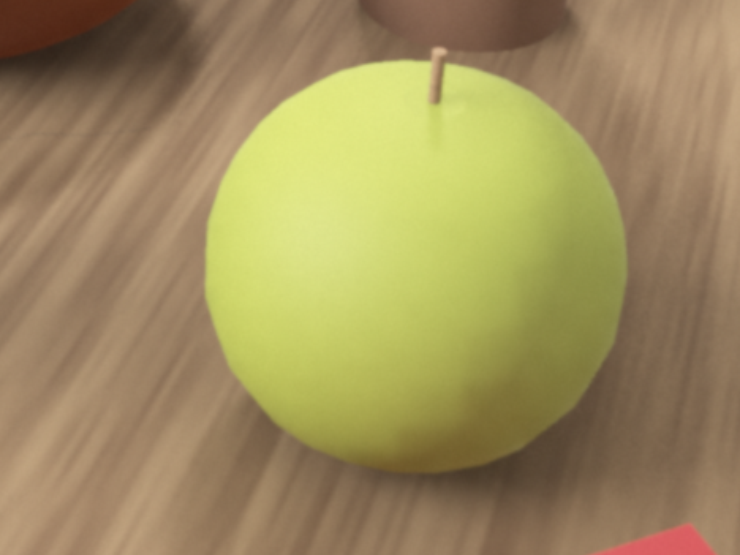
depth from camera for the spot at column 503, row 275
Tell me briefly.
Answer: Maybe 29.2 cm.
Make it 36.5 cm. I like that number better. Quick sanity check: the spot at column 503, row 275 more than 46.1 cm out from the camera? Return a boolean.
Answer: false
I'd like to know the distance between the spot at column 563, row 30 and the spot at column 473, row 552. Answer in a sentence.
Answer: It's about 20.5 cm.
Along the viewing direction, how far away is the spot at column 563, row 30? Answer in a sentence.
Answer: It's about 48.3 cm away.
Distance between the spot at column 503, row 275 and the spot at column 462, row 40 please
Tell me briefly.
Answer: Approximately 18.7 cm.
